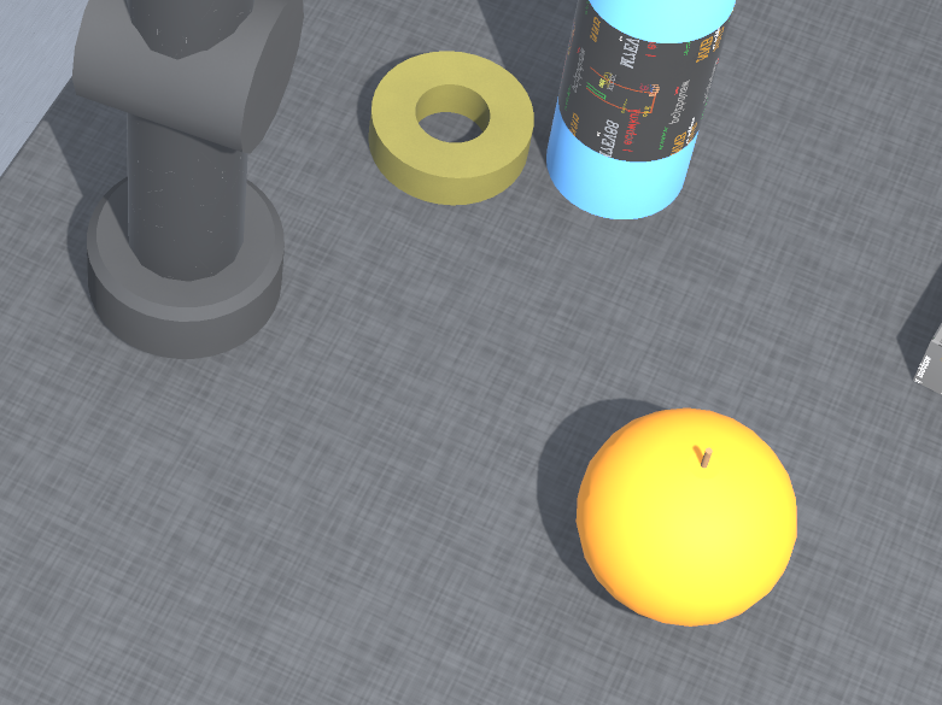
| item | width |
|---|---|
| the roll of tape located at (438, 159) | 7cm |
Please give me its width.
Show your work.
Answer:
True size ≈ 7.0 cm (from the question)
No estimate is needed, so the answer is 7.0 cm.
